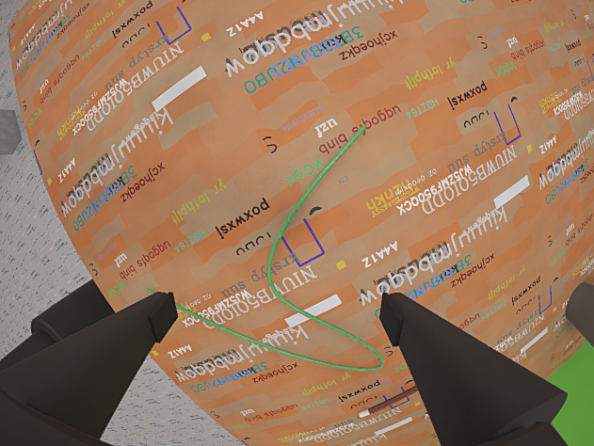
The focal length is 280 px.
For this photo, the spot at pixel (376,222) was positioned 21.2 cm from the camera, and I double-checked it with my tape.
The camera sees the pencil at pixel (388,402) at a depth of 25.2 cm.
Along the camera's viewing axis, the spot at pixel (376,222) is 21.2 cm out.
